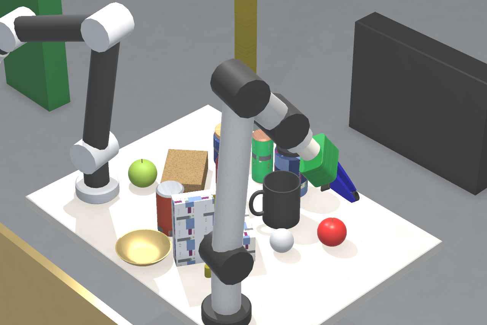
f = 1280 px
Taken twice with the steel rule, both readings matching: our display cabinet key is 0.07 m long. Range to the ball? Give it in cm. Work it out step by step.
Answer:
Real size ≈ 5.5 cm
Edges: (271, 247), (291, 234)
Size in the image = √((291 - 271)² + (247 - 234)²) = 24 px
Depth = focal length × real size / size in the image = 1280 × 5.5 / 24 = 293.3 cm
